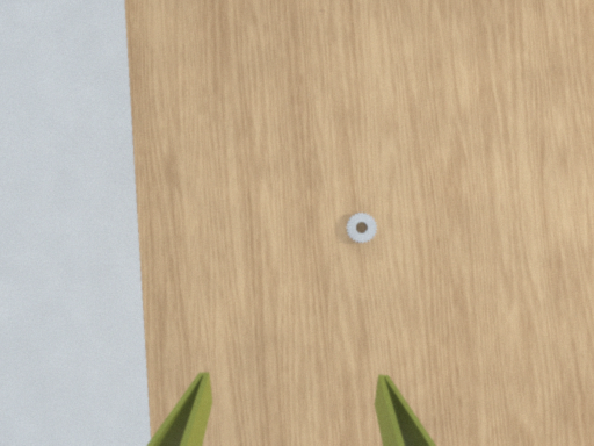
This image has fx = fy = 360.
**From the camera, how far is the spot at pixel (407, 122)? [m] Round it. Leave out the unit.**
0.34

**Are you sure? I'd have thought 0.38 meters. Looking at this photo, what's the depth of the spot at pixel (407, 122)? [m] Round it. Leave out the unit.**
0.34

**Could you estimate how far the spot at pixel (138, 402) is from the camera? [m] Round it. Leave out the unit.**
1.26

